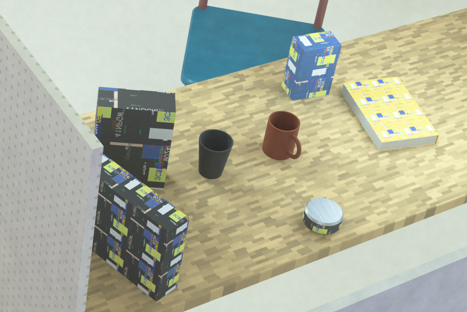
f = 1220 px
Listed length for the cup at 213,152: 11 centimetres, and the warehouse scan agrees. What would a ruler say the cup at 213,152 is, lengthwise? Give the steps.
Physical size ~ 11.0 cm (given)
No estimate is needed, so the answer is 11.0 cm.
